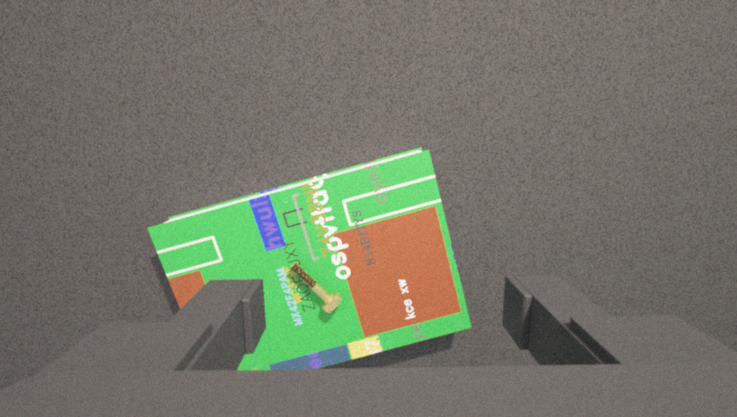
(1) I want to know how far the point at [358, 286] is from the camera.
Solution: Around 27.3 centimetres
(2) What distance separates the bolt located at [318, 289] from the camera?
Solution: Around 26.2 centimetres
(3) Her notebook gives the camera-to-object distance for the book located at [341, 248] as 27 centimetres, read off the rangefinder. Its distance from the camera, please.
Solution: 27 centimetres
